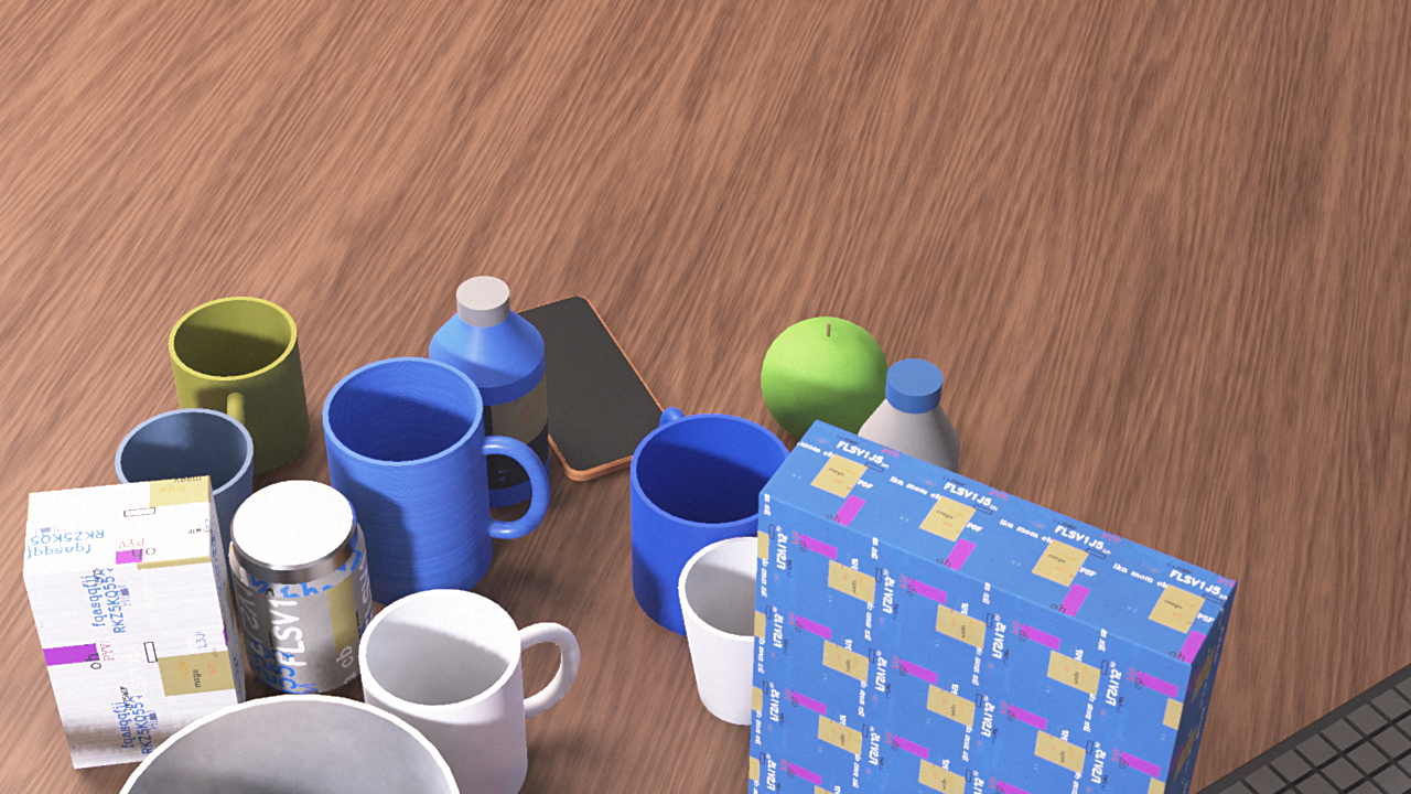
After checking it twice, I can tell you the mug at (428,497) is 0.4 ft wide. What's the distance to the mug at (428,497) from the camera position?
5.4 ft
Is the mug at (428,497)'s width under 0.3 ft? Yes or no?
no
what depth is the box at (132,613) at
5 ft
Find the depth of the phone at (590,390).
6.1 ft
